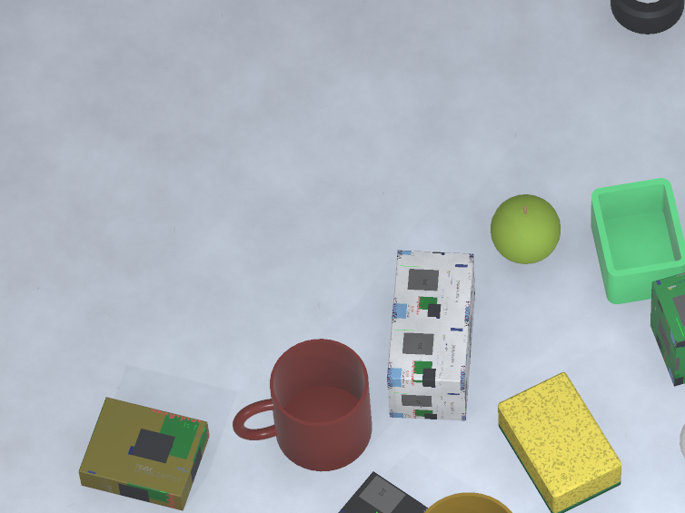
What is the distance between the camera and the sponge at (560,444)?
Approx. 3.73 m
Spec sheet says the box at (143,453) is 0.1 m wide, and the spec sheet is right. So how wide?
0.1 m
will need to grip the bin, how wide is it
Approx. 0.08 m
